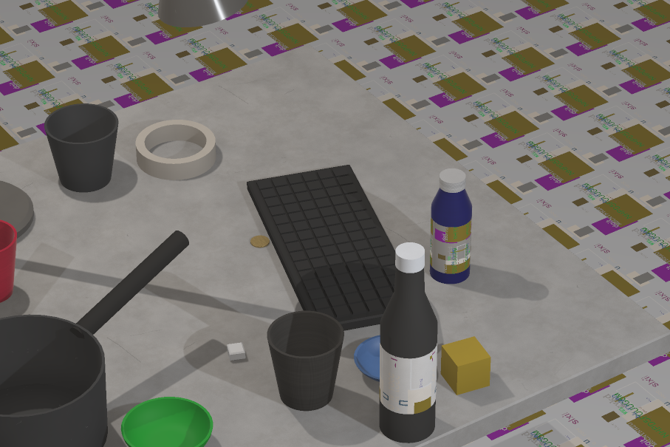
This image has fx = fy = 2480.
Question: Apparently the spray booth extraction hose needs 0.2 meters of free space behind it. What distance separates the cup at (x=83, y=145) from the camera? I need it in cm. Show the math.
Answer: Real size ≈ 10.8 cm
Edge pixels: (73, 190), (83, 104)
Size in pixels = √((83 - 73)² + (190 - 104)²) = 87 px
Distance from the camera = focal length × real size / size in pixels = 2480 × 10.8 / 87 = 307.9 cm
